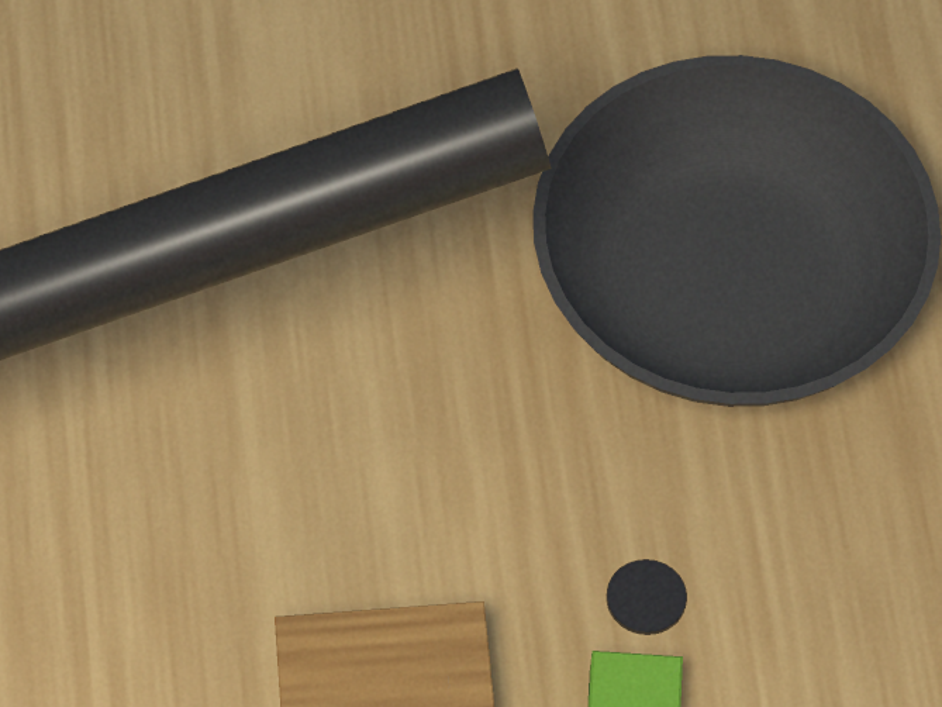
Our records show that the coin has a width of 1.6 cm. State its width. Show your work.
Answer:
True size ~ 1.6 cm (from the question)
There's nothing to calculate: the width is 1.6 cm.
